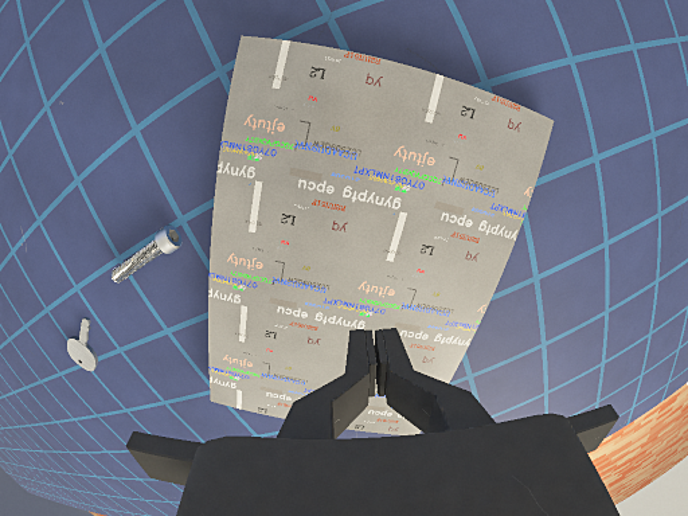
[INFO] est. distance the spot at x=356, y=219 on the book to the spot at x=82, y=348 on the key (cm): 20.9
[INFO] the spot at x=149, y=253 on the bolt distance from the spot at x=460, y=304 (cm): 14.9
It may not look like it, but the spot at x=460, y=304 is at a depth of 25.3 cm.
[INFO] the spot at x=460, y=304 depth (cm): 25.3
